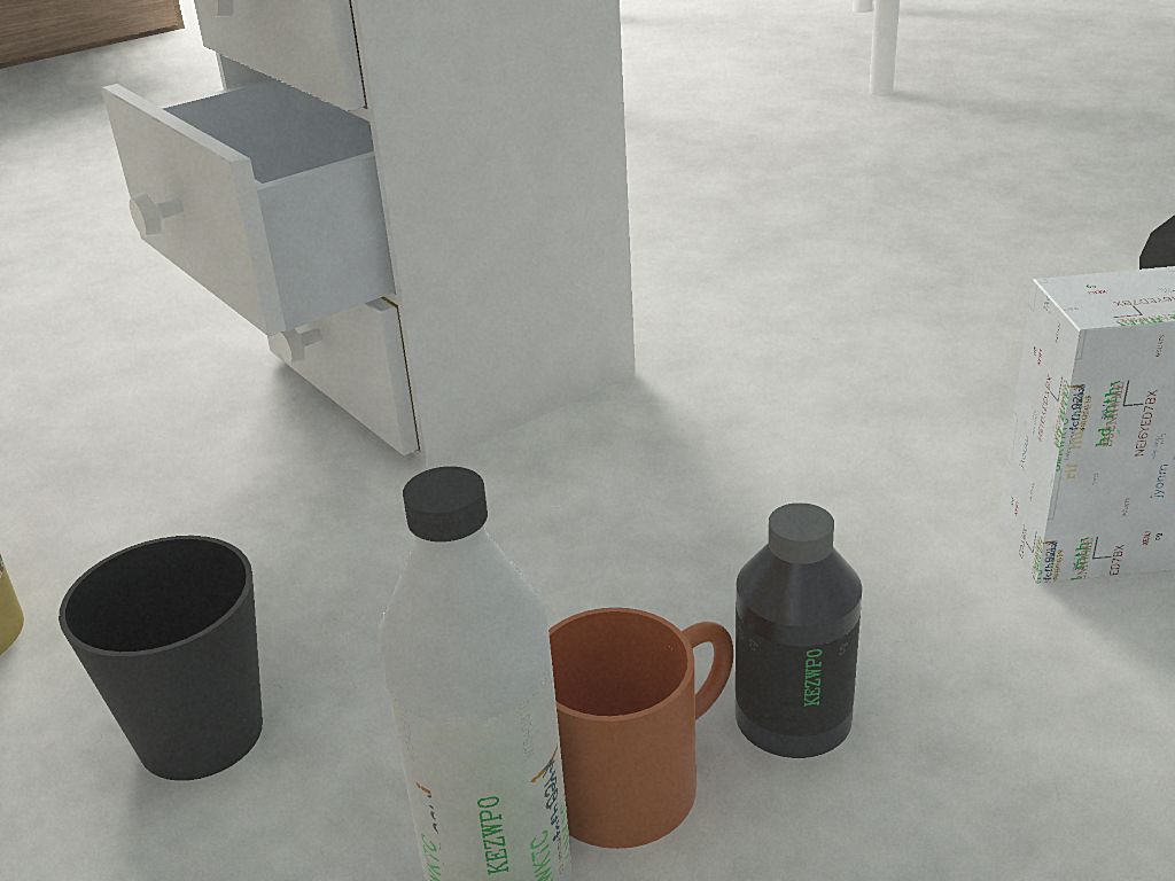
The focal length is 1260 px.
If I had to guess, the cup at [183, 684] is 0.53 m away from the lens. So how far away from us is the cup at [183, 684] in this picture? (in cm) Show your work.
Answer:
Actual size ≈ 12.0 cm
Edge pixels: (126, 548), (249, 751)
Size in the image = √((249 - 126)² + (751 - 548)²) = 237 px
Distance from the camera = focal length × actual size / size in the image = 1260 × 12.0 / 237 = 63.8 cm
